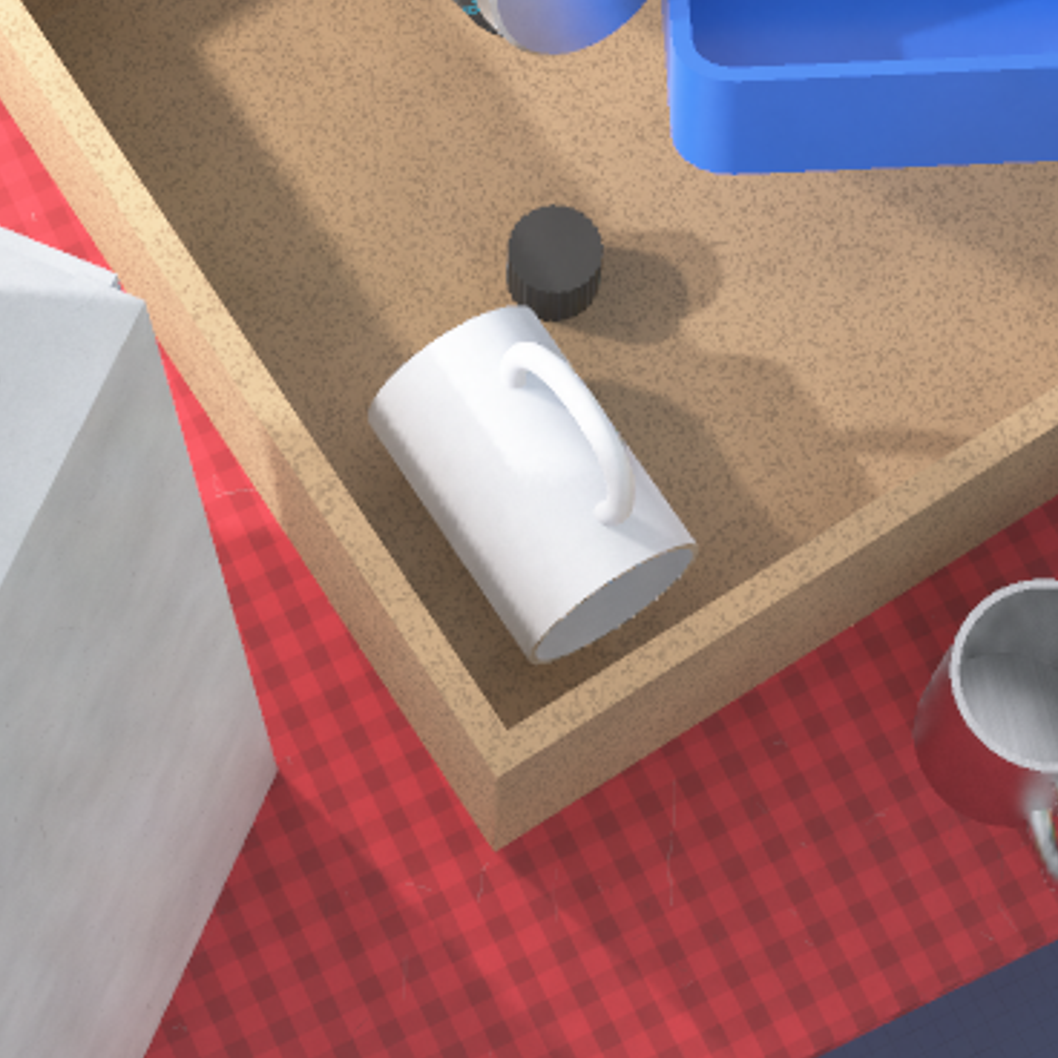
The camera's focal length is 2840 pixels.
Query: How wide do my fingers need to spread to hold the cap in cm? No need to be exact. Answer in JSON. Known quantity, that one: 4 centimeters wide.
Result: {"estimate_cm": 4}
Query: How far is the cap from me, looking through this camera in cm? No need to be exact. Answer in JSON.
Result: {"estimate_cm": 120}
